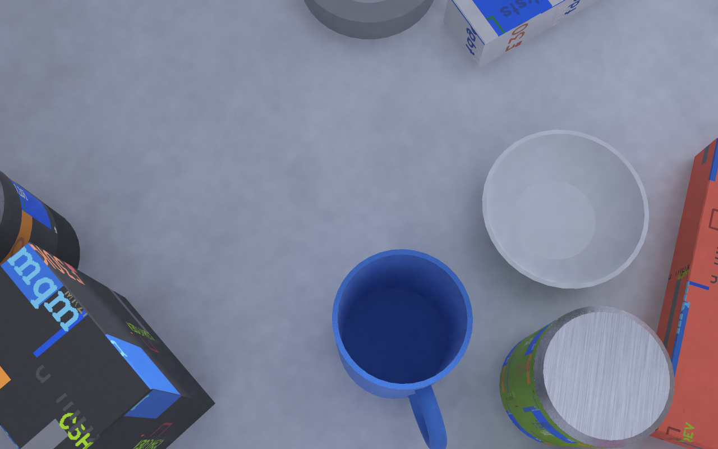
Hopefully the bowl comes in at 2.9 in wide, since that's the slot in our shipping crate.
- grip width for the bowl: 4.3 in
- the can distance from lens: 15.3 in
